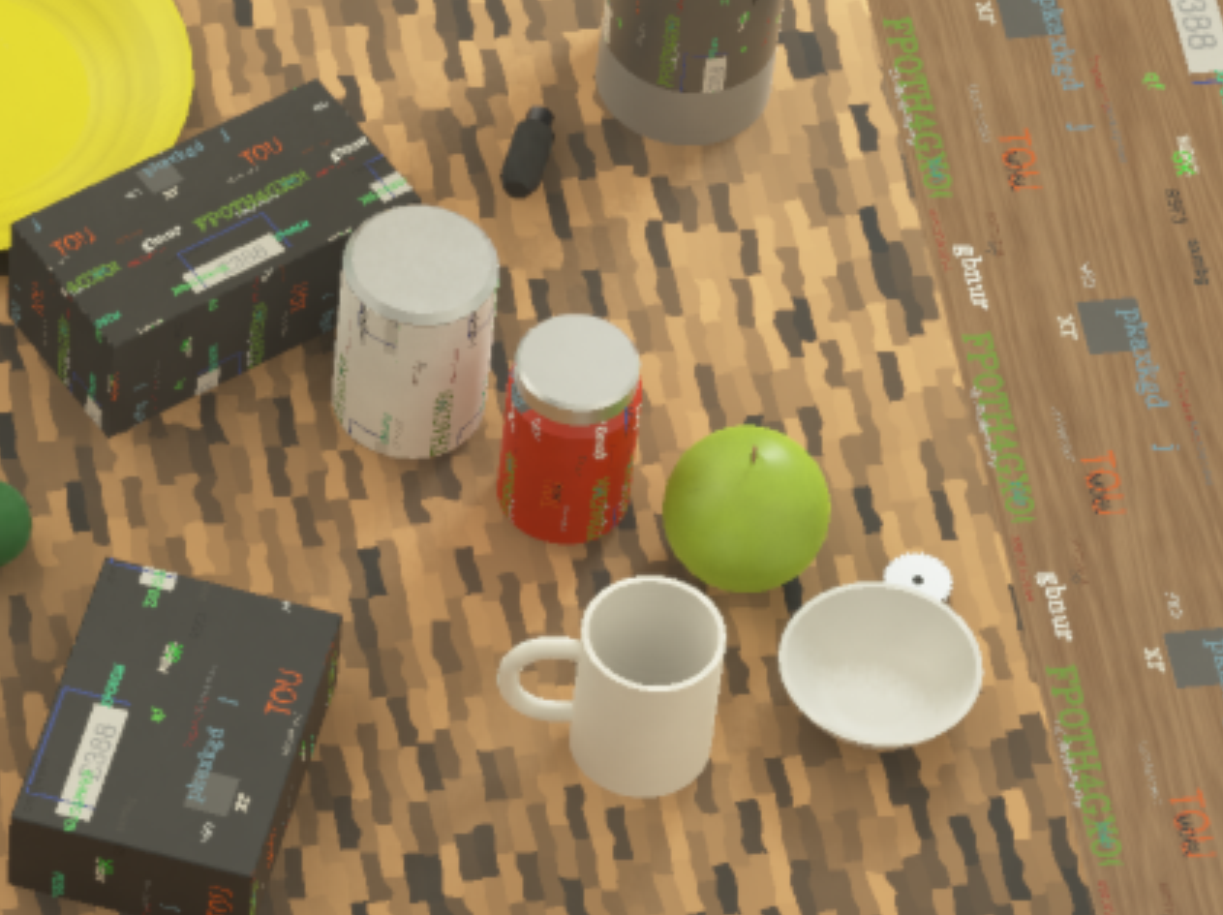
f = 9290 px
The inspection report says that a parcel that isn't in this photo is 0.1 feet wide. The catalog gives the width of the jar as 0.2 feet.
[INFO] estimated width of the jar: 0.2 feet.
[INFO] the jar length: 0.4 feet.
